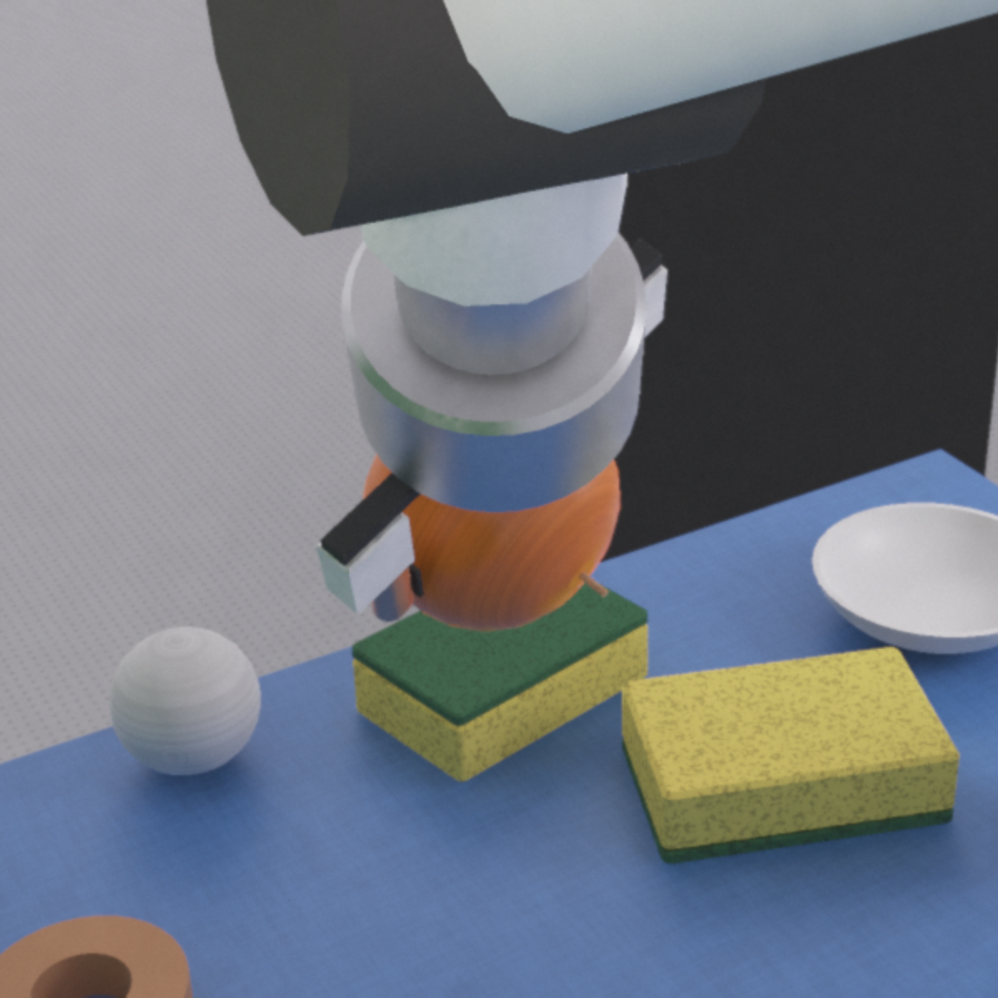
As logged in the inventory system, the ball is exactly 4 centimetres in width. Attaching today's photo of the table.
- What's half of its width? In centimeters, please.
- 2 centimeters
